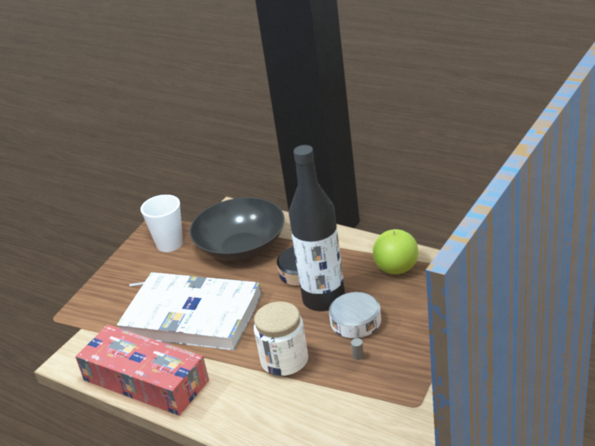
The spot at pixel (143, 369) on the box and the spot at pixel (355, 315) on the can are 0.35 m apart.
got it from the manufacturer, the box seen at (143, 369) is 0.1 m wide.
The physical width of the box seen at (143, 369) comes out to 0.1 m.
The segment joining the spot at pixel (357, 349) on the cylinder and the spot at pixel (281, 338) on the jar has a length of 0.13 m.
